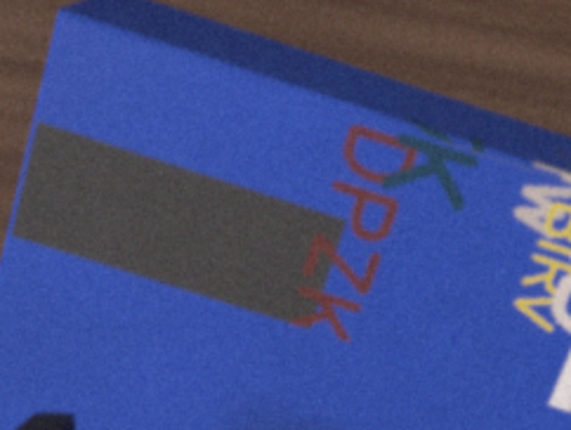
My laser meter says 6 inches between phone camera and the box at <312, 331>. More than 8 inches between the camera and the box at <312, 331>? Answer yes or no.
no
